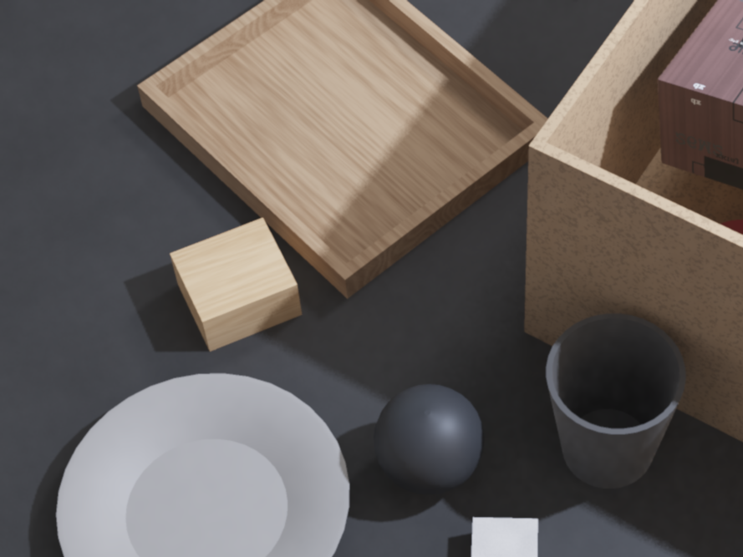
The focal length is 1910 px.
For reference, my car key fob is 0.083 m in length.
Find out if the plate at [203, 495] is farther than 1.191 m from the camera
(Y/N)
N
